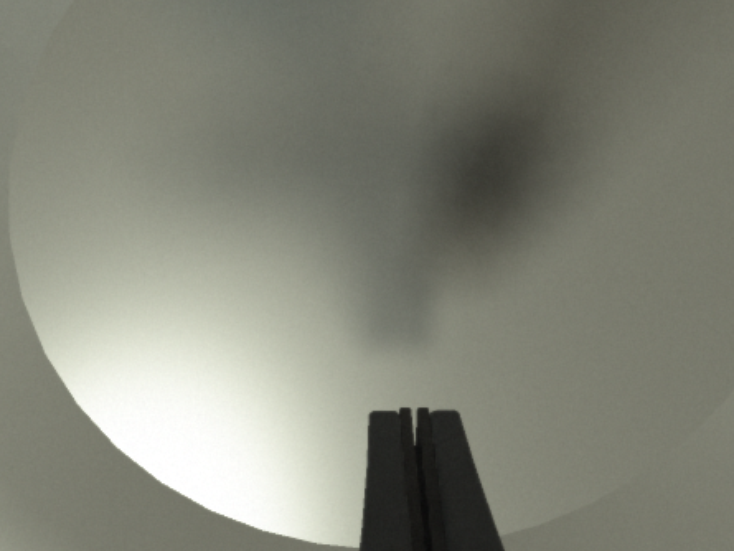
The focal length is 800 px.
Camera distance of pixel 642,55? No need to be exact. 5 inches
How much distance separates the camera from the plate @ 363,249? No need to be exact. 5 inches
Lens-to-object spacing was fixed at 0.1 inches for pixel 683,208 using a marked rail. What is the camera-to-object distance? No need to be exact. That 0.1 inches doesn't fit this picture. I'd estimate 5 inches.
